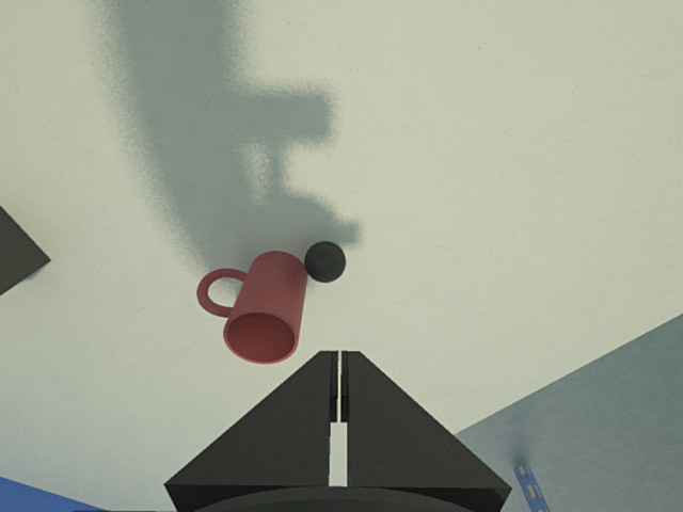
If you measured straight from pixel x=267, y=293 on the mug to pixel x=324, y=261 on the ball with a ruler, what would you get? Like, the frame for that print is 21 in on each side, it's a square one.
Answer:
2.4 in.
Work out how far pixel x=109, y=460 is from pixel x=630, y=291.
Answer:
32.1 in.
